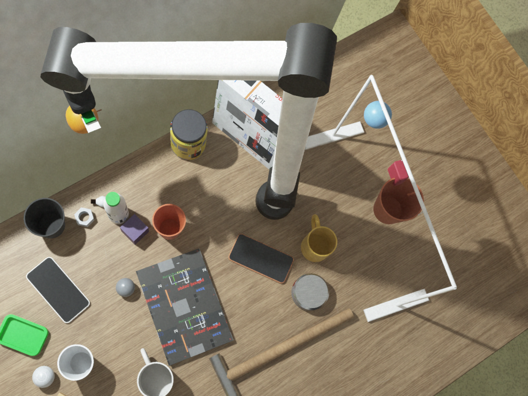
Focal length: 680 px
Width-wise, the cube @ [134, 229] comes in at 0.05 meters.
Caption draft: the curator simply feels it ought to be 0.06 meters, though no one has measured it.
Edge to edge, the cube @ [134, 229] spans 0.05 meters.
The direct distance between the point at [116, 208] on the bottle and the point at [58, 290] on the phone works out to 0.24 meters.
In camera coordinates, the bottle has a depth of 1.48 meters.
